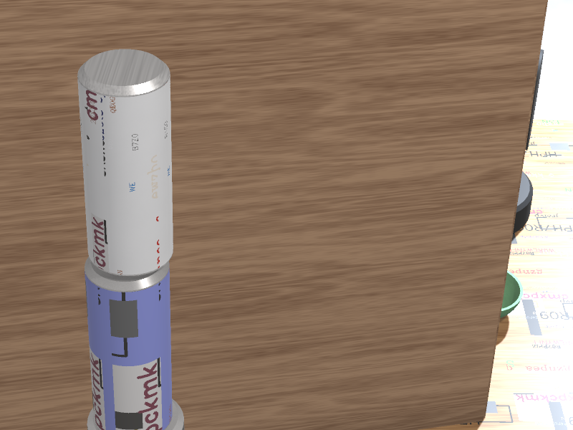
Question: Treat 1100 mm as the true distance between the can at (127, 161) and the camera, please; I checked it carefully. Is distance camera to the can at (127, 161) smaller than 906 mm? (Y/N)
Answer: N

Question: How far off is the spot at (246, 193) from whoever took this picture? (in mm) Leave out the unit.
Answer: 1430

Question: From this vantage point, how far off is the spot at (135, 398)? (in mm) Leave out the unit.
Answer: 1233

